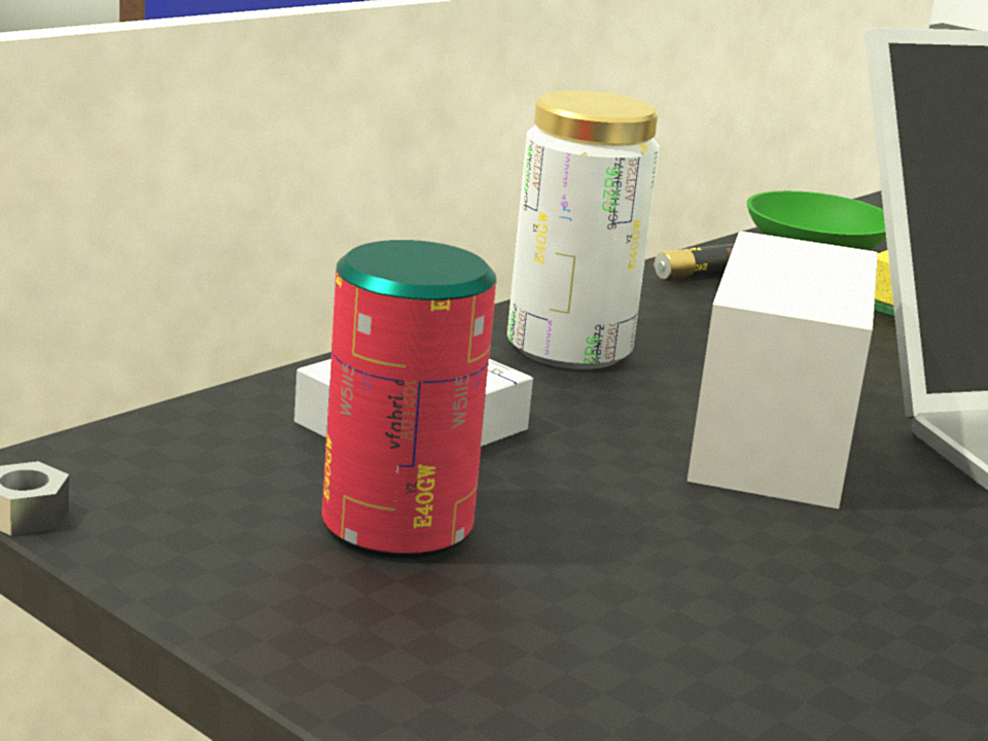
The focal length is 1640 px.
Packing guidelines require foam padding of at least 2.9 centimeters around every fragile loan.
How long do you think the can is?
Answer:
About 13.2 centimeters.
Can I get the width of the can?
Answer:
About 6.4 centimeters.
